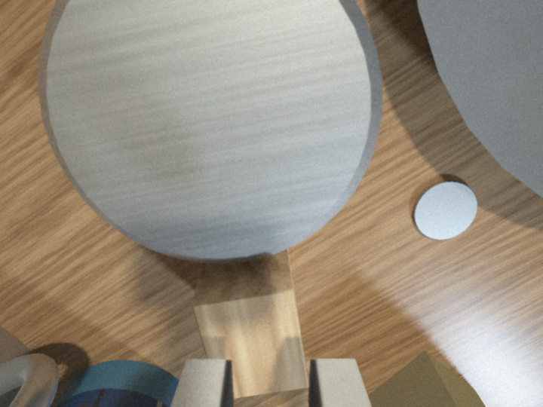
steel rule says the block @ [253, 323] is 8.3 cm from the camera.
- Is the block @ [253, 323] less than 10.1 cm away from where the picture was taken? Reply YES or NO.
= YES
